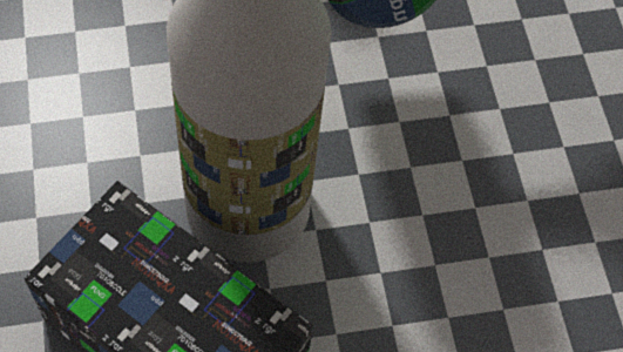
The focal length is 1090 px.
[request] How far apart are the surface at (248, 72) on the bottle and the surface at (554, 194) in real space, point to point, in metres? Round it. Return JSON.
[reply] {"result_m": 0.28}
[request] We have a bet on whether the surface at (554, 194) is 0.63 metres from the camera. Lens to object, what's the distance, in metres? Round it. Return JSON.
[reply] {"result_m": 0.68}
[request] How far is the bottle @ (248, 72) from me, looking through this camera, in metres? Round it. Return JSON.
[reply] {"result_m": 0.47}
